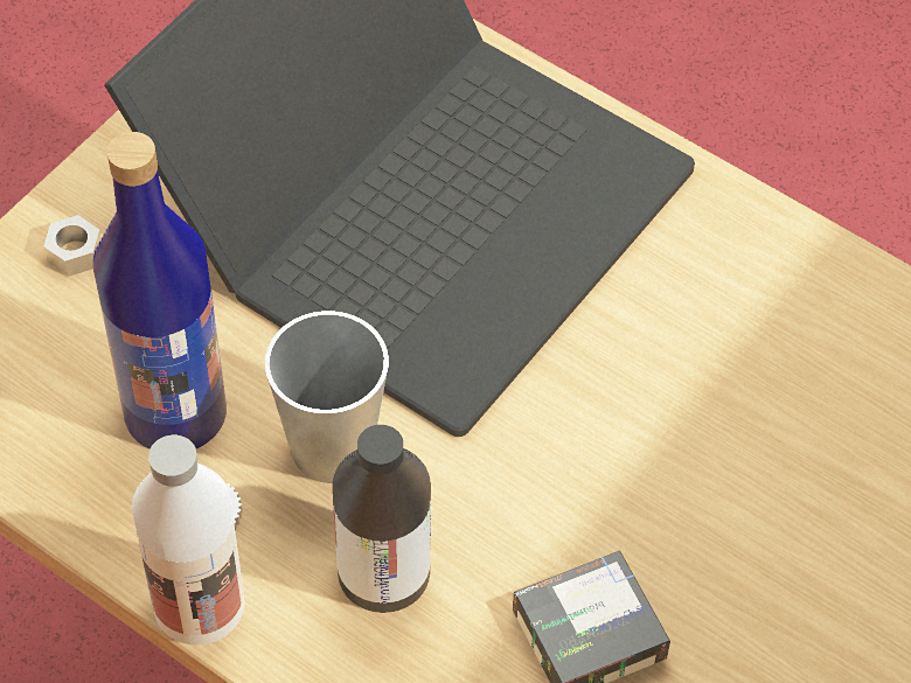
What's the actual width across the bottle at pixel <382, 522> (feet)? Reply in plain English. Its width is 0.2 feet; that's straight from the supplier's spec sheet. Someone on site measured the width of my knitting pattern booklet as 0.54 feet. In reality, the bottle at pixel <382, 522> is 0.2 feet wide.
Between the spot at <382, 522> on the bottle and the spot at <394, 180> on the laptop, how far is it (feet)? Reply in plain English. In the real scene, the spot at <394, 180> on the laptop and the spot at <382, 522> on the bottle are separated by 1.2 feet, point to point.
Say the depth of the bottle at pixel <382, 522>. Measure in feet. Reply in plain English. The range from the camera to the bottle at pixel <382, 522> is 4.6 feet.
